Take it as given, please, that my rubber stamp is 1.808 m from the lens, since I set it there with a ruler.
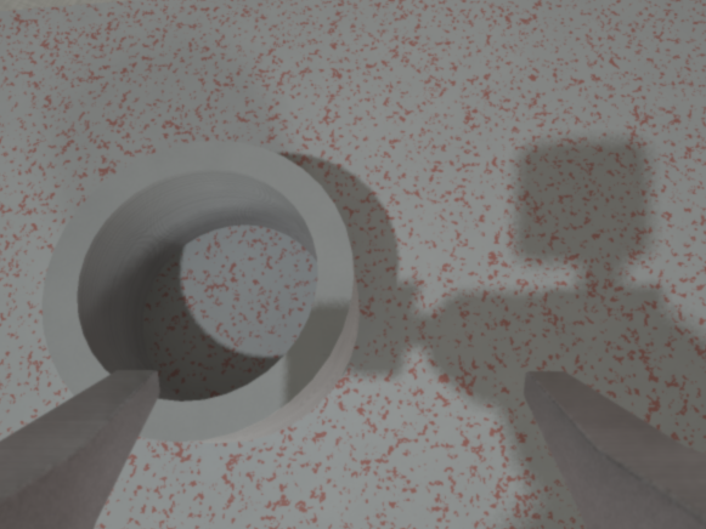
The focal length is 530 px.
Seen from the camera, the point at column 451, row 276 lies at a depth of 0.21 m.
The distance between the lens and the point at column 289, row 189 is 0.173 m.
